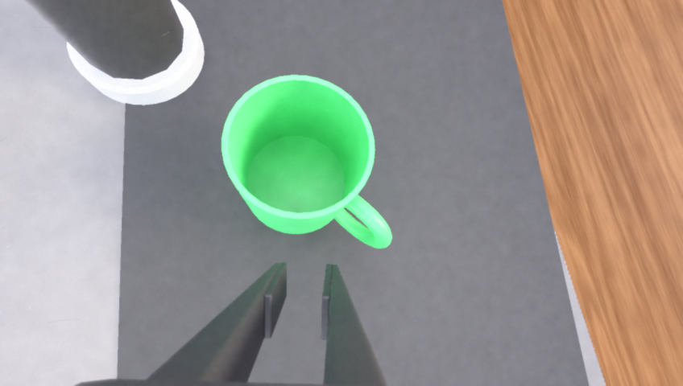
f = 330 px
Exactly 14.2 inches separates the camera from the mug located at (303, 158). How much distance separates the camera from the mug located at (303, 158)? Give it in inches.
14.2
